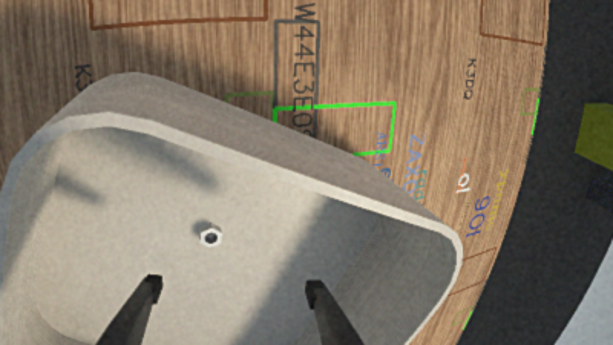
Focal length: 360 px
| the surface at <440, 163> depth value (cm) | 26 |
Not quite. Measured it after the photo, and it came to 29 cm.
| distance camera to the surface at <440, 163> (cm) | 29 |
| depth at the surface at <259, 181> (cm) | 23 |
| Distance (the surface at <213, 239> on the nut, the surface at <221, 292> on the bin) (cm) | 5 |
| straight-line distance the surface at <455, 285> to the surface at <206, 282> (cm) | 29 |
